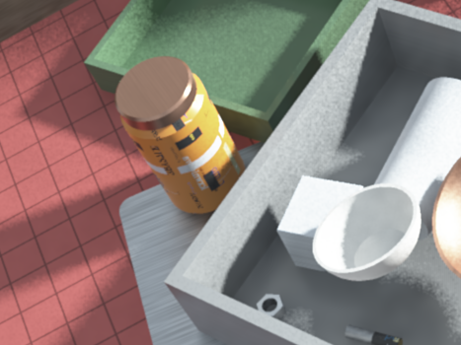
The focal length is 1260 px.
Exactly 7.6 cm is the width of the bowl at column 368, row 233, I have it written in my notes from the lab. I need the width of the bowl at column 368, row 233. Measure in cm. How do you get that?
Physical size ≈ 7.6 cm, as given
So the width is 7.6 cm.
